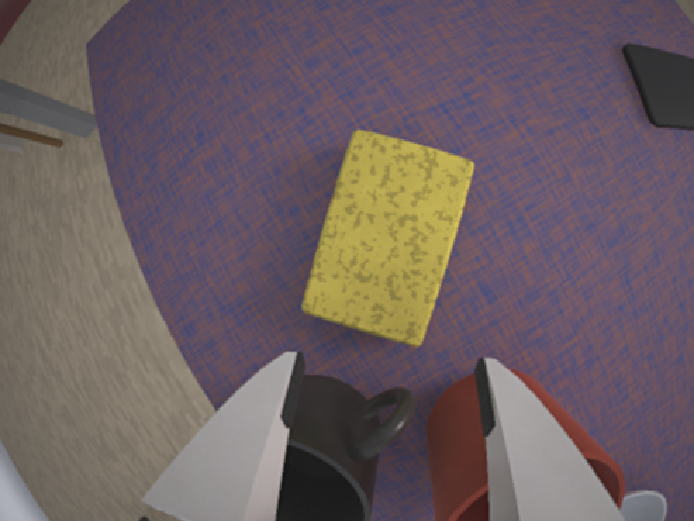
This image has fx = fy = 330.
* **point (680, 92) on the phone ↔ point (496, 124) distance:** 19.2 cm
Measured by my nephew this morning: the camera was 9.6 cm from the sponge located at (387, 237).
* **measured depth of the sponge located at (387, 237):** 9.6 cm
